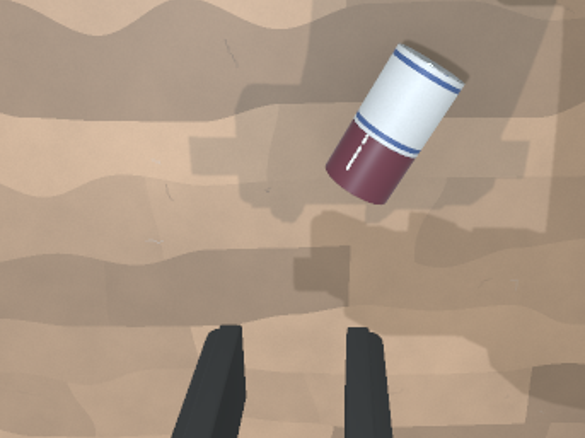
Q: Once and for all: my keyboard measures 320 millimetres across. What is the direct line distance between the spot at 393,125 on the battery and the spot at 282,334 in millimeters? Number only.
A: 114
